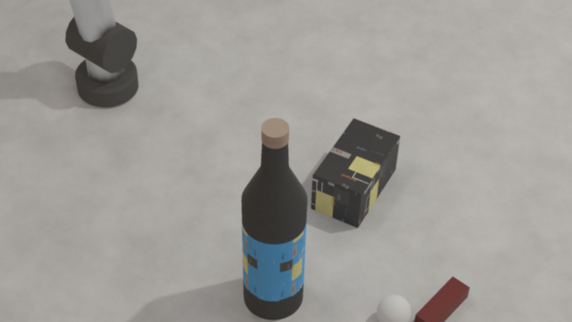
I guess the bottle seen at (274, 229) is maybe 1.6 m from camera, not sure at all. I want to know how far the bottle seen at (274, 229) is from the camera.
Approximately 1.21 m.
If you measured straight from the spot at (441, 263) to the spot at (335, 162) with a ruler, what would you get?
Approximately 0.19 m.
